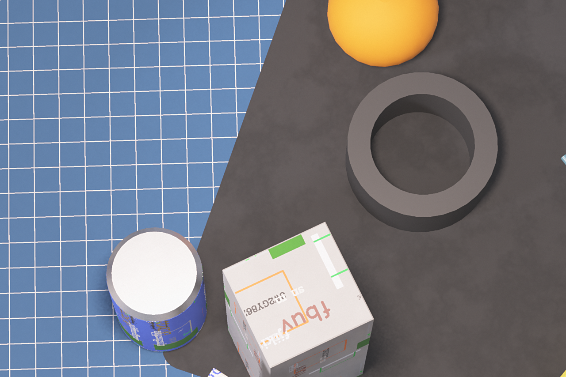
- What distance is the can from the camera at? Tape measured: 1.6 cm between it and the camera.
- I think there's been a mix-up: it looks like 1.64 metres, not 1.6 cm.
